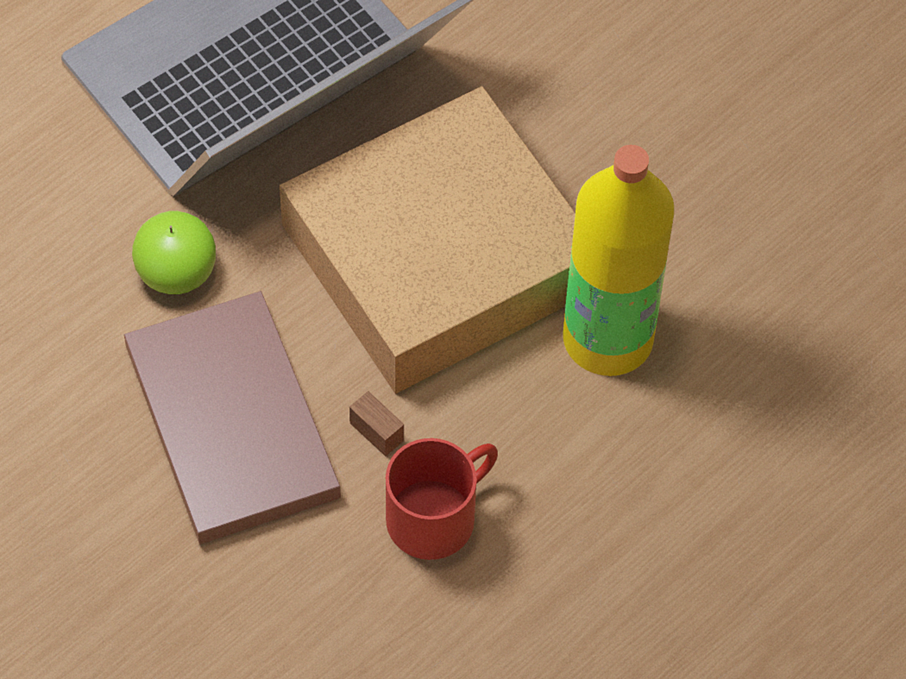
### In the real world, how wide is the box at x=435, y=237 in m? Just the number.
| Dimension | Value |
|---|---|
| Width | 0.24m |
0.24

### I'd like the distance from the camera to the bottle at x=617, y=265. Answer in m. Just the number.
2.5

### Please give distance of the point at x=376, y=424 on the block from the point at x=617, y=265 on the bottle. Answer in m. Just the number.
0.28

